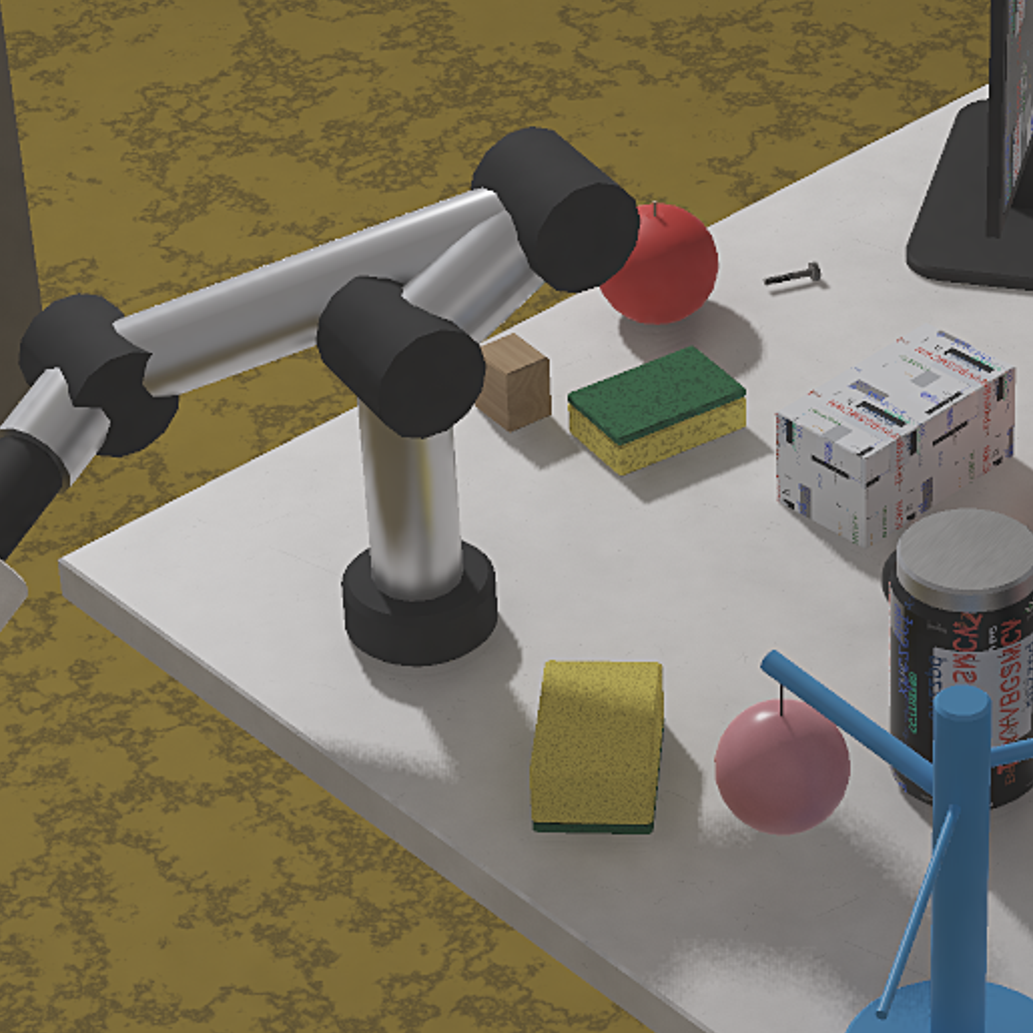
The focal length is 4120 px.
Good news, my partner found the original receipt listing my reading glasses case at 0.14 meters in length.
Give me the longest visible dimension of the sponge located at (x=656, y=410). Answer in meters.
0.1 meters.

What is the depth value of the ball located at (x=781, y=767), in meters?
1.99 meters.

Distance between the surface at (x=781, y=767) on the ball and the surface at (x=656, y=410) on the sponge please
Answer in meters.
0.5 meters.

